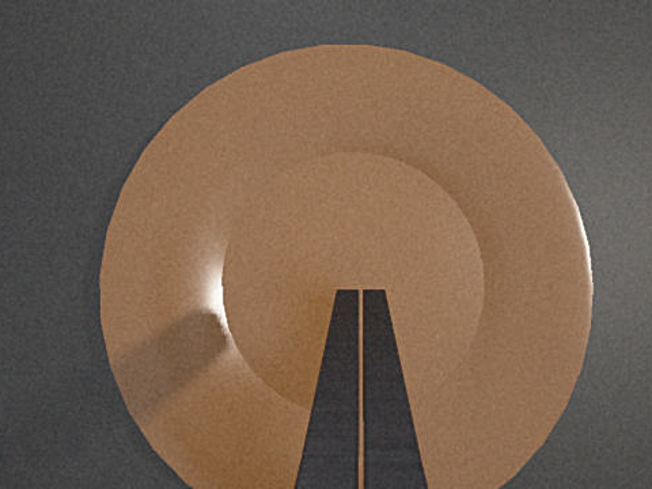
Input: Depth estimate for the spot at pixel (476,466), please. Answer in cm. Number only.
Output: 16.4
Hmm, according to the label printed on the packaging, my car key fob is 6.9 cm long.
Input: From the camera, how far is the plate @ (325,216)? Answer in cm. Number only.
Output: 17.8
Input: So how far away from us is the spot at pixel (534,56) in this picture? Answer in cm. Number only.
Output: 19.3
